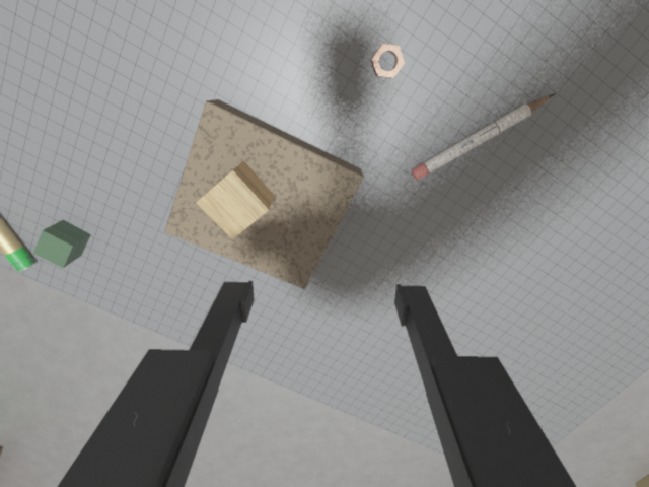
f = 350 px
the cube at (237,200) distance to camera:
8.8 inches
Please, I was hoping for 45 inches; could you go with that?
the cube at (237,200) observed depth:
8.8 inches
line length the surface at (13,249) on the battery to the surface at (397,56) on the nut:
13.3 inches
